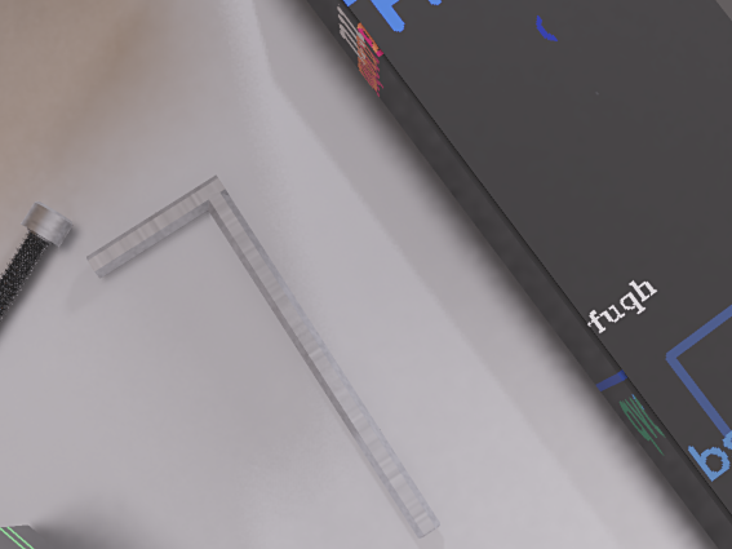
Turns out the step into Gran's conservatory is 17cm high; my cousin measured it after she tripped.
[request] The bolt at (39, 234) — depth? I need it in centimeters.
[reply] 34.8cm, roughly.
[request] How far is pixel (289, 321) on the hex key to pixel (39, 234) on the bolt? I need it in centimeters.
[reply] ~5.5cm
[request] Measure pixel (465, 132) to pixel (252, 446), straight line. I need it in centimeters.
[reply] It comes to 8.1cm.
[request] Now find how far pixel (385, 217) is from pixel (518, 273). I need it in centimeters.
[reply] Approximately 3.1cm.
